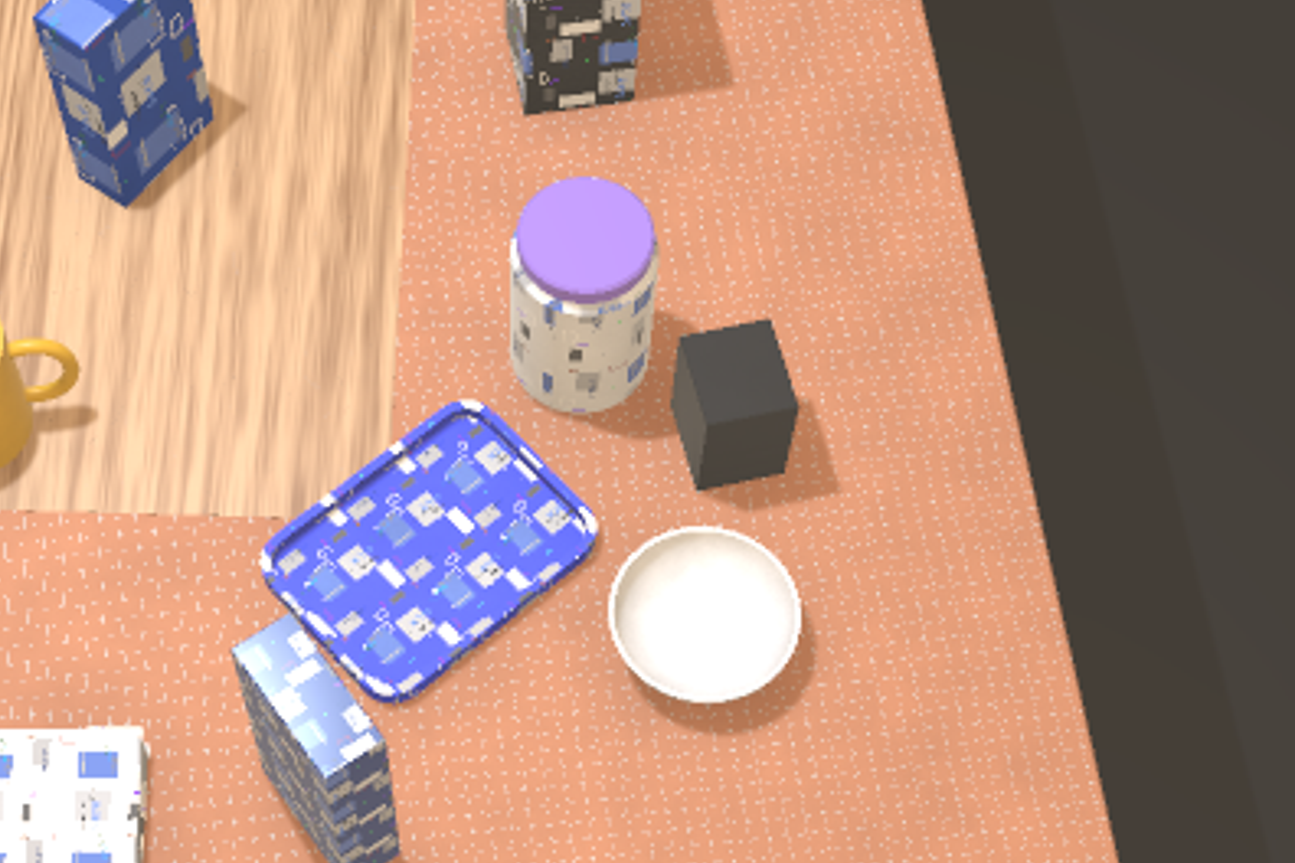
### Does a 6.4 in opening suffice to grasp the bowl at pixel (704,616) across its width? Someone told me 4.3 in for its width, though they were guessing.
yes

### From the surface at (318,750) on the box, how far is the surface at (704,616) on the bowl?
~12.5 in

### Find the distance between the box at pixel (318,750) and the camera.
~46.4 in

